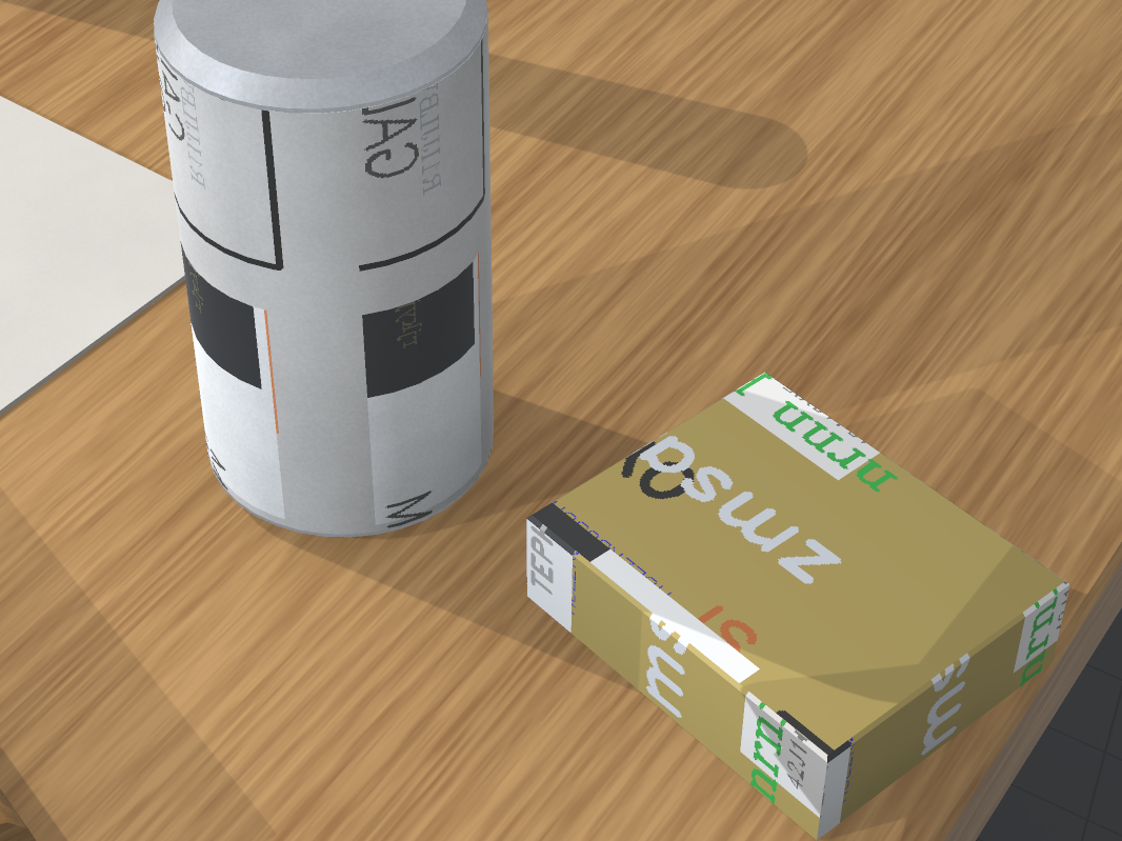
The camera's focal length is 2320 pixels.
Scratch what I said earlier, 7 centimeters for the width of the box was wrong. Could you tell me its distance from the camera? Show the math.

Actual size ≈ 8.9 cm
Endpoints: (634, 452), (962, 729)
Size in pixels = sqrt((962 - 634)^2 + (729 - 452)^2) = 429 px
Distance = focal length * actual size / size in pixels = 2320 * 8.9 / 429 = 48.1 cm
